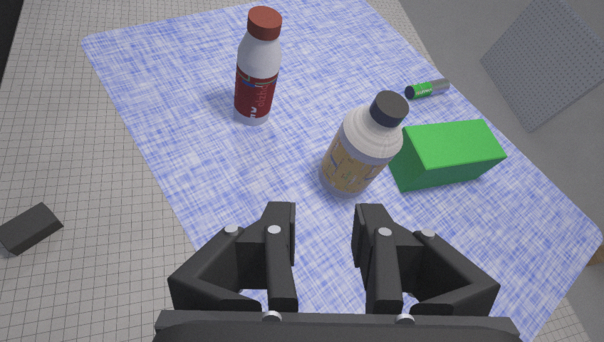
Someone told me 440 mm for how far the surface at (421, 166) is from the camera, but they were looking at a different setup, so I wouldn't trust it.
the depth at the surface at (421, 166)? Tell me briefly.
Depth: 334 mm.
